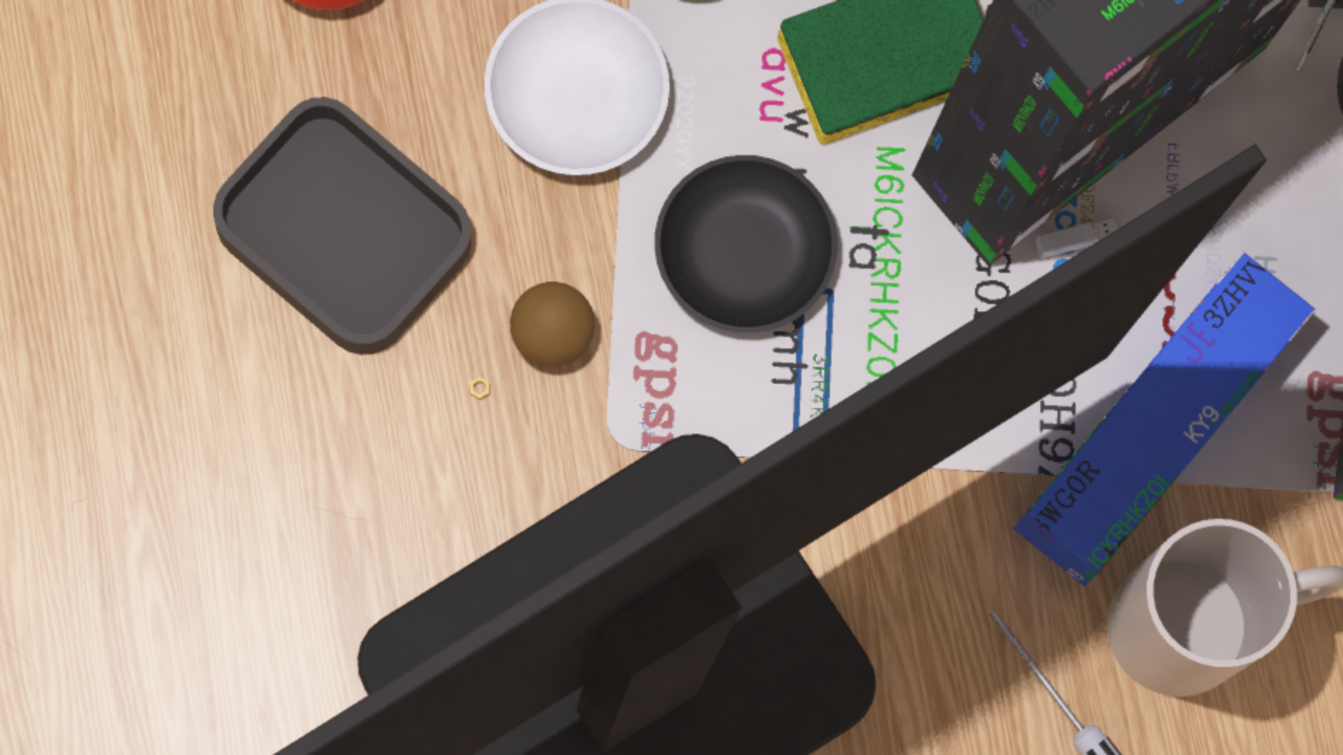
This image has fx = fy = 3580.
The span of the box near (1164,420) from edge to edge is 5 centimetres.
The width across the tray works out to 12 centimetres.
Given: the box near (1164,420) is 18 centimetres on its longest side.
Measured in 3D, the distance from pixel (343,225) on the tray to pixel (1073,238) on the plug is 37 centimetres.
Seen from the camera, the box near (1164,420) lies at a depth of 177 centimetres.
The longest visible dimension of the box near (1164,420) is 18 centimetres.
